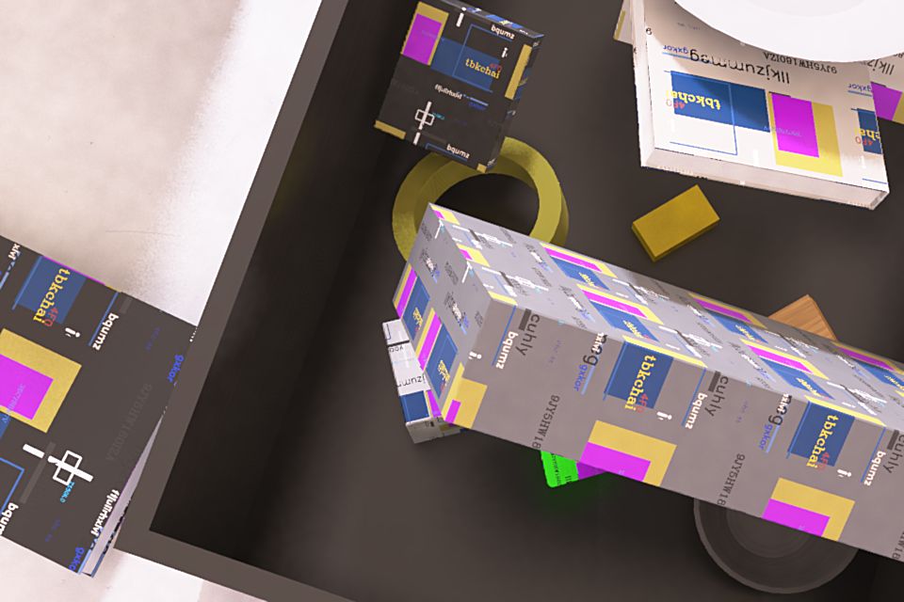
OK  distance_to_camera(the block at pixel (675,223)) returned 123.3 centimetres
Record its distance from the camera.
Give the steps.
Depth ~ 123.3 cm (given)
Answer: 123.3 cm
